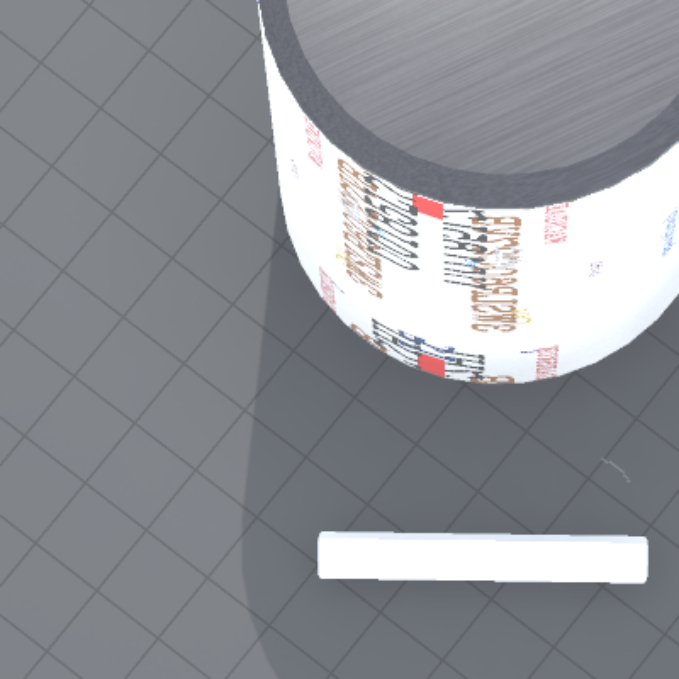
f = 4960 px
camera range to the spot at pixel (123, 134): 851 millimeters
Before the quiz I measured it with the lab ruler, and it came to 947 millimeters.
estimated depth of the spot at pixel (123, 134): 947 millimeters
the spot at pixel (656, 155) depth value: 820 millimeters
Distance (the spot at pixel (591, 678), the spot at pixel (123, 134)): 138 millimeters
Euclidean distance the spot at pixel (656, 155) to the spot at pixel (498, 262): 42 millimeters
